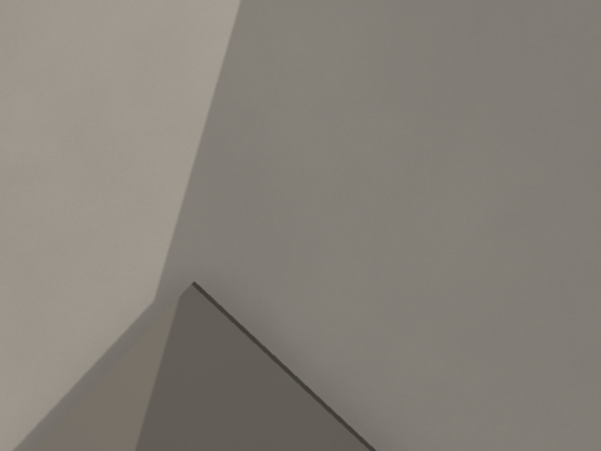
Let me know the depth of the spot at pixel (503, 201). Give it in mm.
About 207 mm
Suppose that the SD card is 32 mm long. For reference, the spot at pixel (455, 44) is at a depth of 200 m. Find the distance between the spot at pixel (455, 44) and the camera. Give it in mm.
I think there's been a mix-up: it looks like 205 mm, not 200 m.
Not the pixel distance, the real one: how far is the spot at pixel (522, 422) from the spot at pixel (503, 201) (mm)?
About 63 mm
